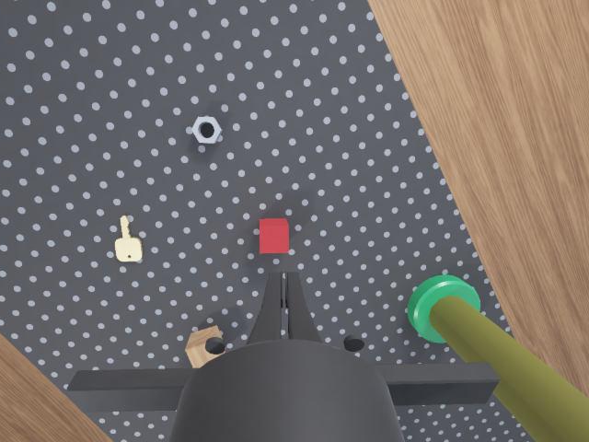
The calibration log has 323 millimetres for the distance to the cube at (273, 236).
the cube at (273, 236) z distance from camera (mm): 323
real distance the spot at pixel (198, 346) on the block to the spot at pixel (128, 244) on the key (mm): 142
